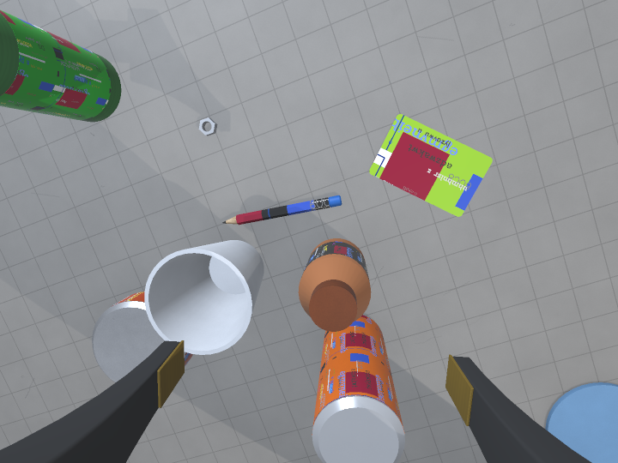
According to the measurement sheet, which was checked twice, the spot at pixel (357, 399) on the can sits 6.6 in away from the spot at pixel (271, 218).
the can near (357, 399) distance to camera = 8.4 in.
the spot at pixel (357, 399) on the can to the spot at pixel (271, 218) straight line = 6.6 in.
